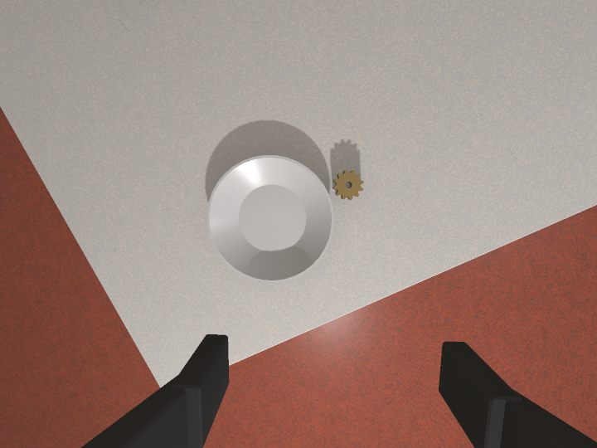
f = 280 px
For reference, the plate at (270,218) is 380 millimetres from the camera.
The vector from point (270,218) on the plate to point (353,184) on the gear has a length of 117 millimetres.
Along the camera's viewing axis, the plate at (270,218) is 380 millimetres out.
